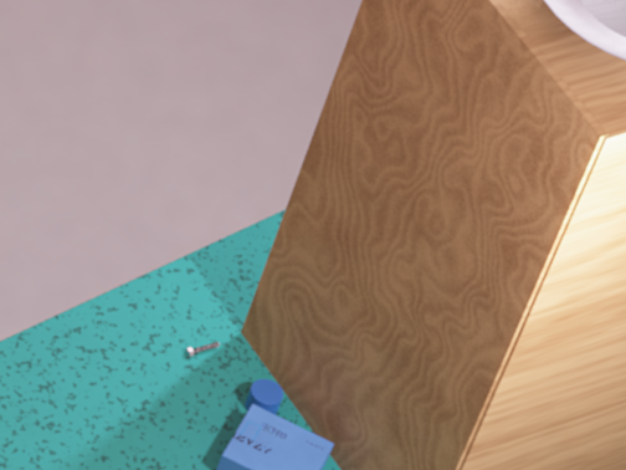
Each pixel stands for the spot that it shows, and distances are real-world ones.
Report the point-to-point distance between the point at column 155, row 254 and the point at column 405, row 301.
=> about 1.22 m
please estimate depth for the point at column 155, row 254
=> about 4.96 m
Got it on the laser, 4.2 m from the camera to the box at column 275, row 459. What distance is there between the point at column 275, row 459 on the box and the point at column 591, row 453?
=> about 0.32 m
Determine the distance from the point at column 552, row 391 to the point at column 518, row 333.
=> about 0.14 m
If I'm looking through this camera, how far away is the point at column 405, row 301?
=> about 4.08 m
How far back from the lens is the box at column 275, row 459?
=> 4.2 m
